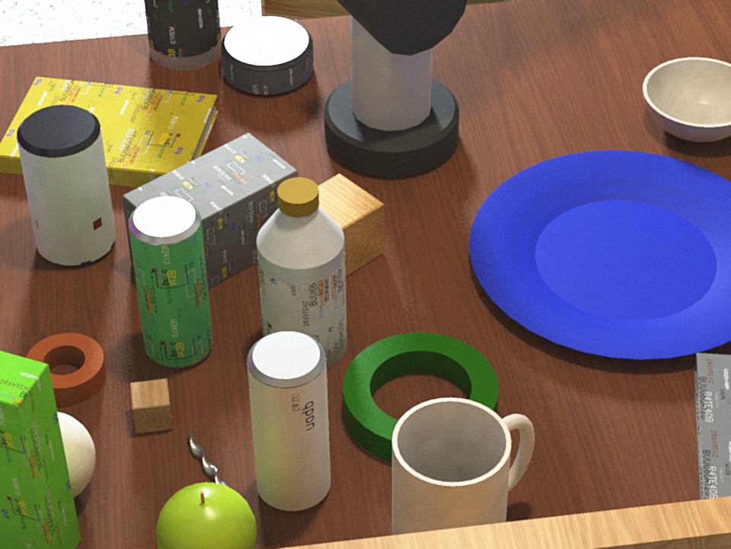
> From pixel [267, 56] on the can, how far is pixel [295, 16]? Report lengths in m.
0.97m
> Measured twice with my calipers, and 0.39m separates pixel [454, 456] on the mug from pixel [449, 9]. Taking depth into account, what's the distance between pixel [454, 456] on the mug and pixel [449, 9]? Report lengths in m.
0.39m
